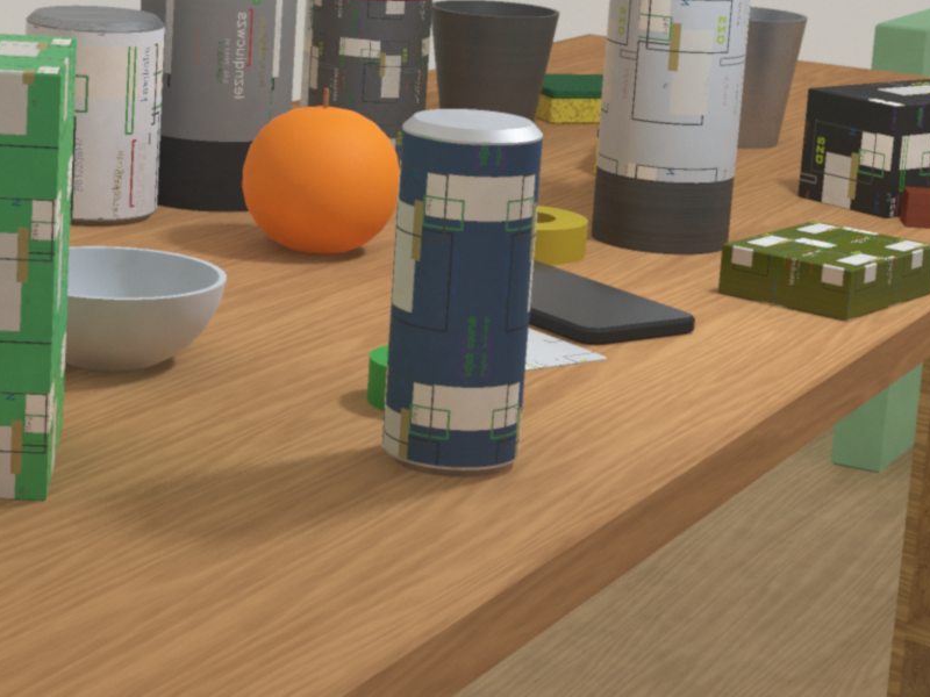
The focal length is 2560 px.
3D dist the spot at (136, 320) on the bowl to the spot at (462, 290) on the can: 17 cm
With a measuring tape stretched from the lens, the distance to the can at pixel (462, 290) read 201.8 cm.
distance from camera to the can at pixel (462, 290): 201.8 cm
